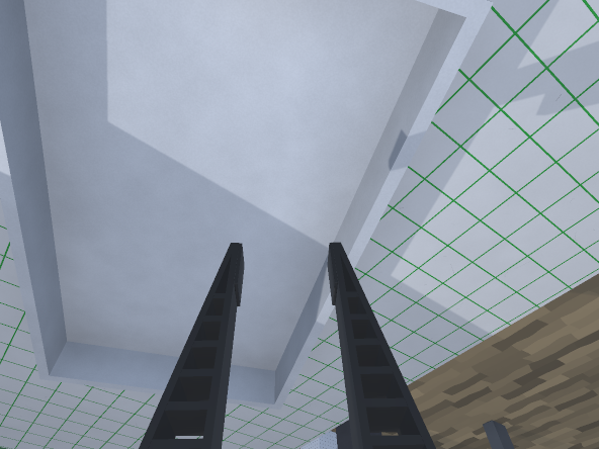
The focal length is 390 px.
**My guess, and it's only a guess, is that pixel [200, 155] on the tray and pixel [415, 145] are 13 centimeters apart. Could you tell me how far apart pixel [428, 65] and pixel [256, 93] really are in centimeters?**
7 centimeters

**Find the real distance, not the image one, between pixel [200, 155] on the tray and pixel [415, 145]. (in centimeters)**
10 centimeters

